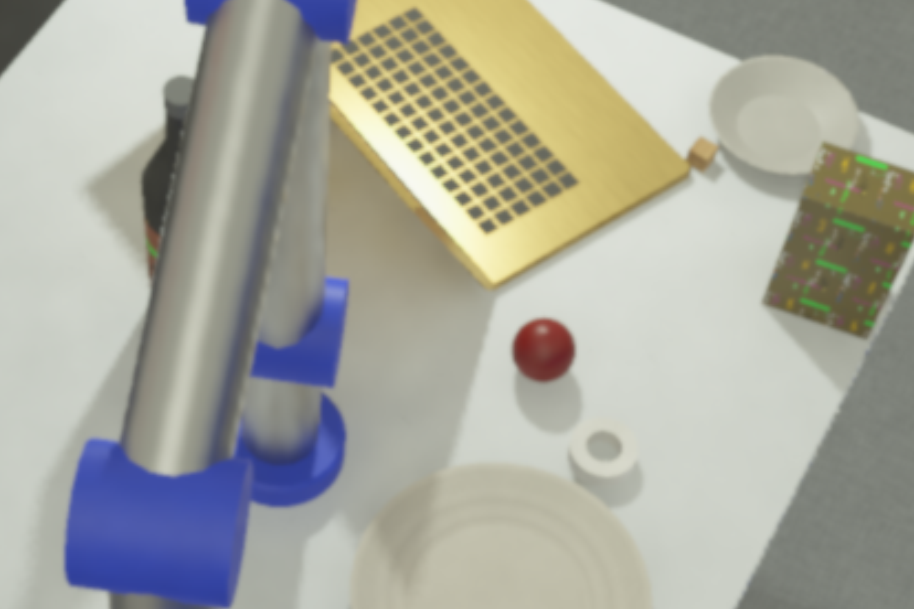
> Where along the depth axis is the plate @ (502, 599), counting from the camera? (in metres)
1.67 m
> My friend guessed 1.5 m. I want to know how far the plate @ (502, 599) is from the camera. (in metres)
1.67 m
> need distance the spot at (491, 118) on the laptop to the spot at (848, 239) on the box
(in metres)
0.38 m
